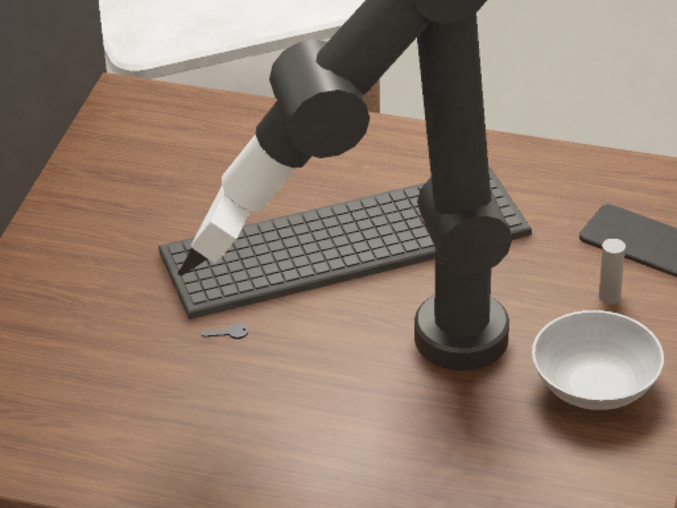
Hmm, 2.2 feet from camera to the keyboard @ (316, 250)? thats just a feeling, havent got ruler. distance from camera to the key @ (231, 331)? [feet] 7.9 feet
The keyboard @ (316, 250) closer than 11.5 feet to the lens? yes
